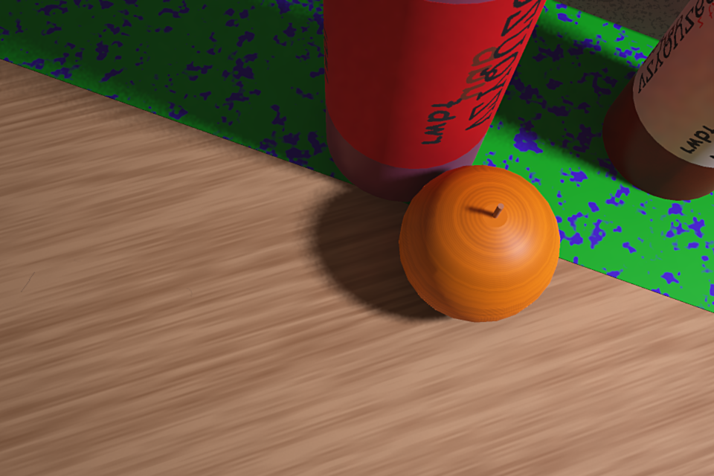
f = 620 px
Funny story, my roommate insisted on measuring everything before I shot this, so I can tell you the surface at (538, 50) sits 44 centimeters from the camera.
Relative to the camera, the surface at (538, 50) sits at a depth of 44 centimeters.
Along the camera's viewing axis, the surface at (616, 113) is 40 centimeters out.
